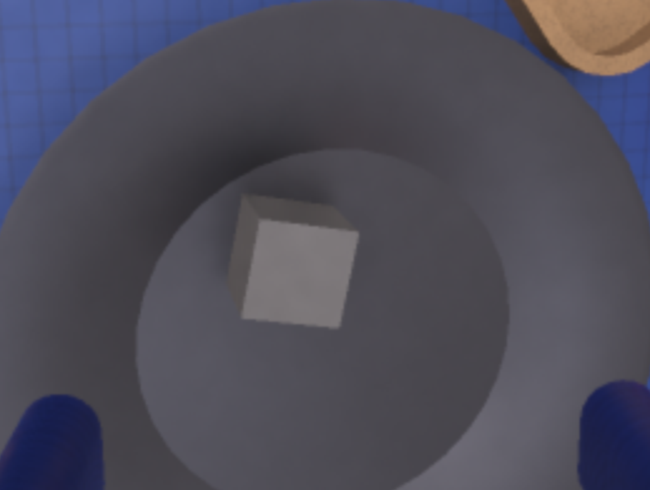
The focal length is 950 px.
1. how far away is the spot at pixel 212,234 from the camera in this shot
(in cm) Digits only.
26.9
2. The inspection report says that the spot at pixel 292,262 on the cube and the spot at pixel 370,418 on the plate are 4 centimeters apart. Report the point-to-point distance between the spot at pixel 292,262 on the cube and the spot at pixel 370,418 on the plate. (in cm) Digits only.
4
